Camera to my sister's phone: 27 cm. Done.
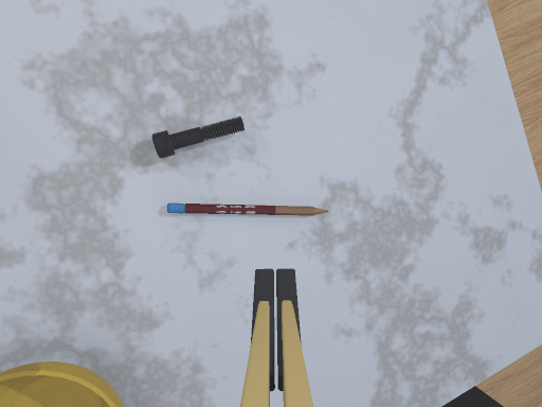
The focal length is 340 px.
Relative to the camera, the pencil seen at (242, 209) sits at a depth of 27 cm.
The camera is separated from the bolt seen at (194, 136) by 25 cm.
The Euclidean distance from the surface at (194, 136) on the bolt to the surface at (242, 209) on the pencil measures 6.6 cm.
